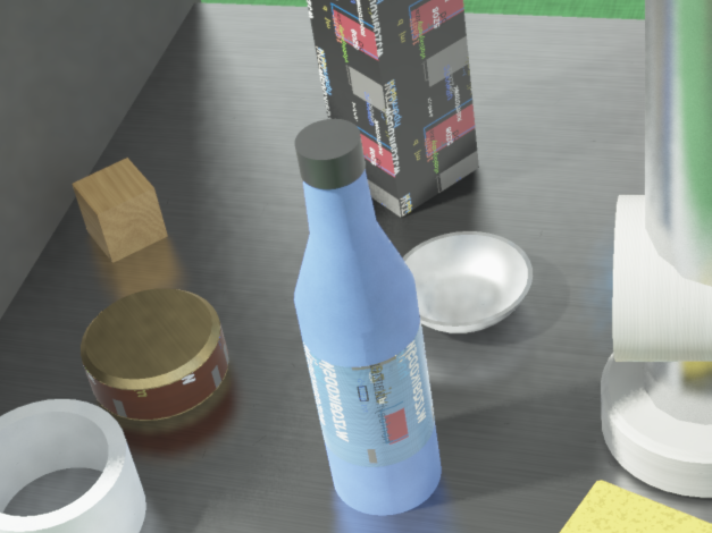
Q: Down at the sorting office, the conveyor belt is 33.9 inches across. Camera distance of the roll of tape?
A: 35.6 inches
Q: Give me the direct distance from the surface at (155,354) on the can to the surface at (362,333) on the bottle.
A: 7.8 inches
